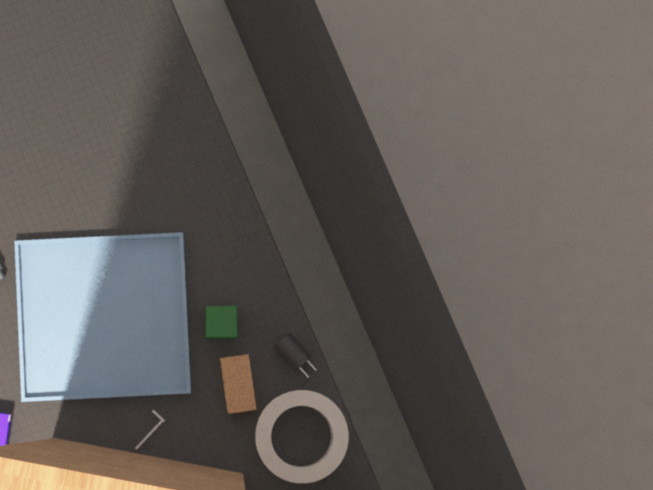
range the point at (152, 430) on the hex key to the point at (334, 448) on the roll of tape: 0.23 meters
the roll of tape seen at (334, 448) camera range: 2.2 meters
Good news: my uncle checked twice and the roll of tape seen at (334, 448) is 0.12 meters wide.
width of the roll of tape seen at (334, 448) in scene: 0.12 meters
